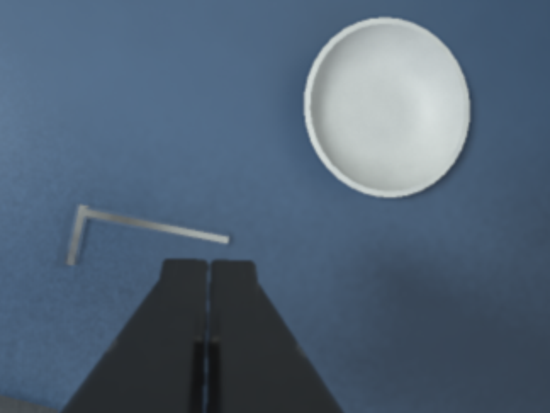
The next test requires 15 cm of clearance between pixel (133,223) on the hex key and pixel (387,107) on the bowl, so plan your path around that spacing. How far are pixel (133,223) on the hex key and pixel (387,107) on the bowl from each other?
I'd say 15.1 cm.
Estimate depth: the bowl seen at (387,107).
31.8 cm or so.
